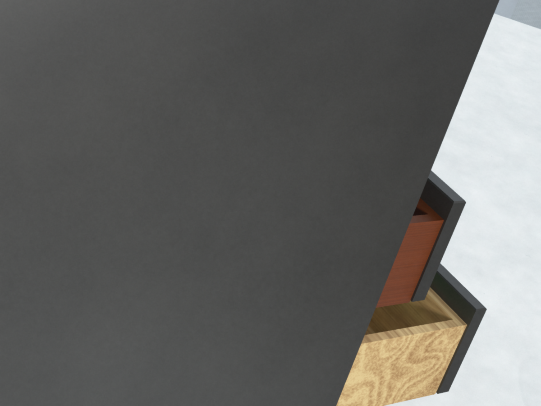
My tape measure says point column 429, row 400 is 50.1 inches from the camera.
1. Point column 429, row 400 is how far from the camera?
The z-distance from the camera to point column 429, row 400 is 50.1 inches.
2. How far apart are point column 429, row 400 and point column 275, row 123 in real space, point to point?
Between point column 429, row 400 and point column 275, row 123, the distance is 26.3 inches.
